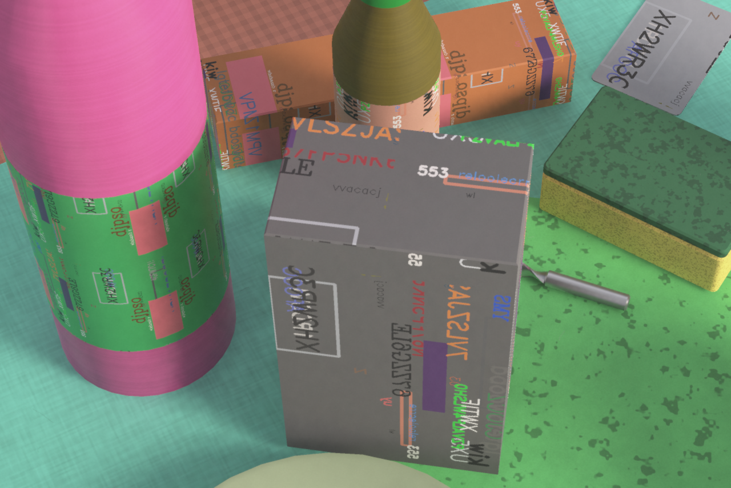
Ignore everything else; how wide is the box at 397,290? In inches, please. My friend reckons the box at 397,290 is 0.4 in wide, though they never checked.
4 in
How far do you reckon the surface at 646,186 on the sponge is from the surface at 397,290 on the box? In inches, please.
8.3 in
